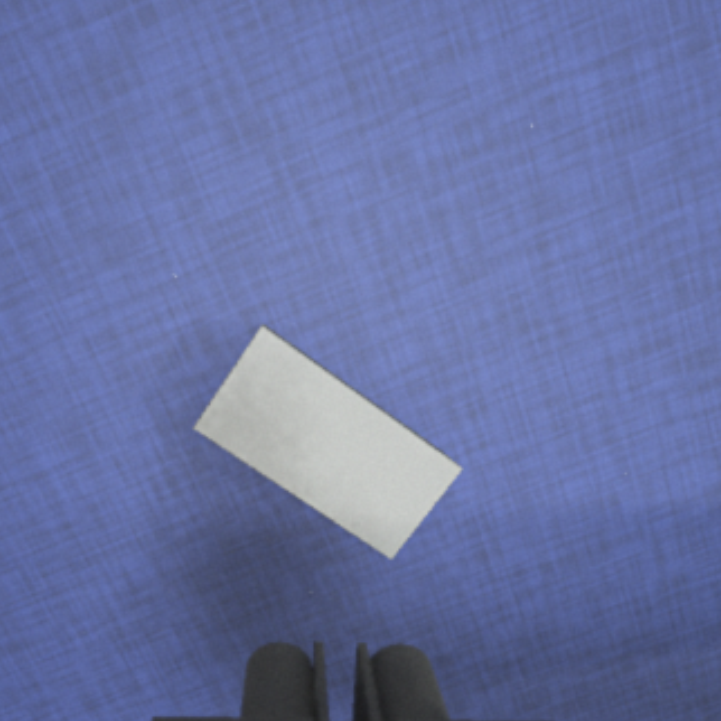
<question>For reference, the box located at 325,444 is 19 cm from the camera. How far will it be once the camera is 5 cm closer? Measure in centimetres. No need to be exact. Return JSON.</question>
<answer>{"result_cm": 14}</answer>
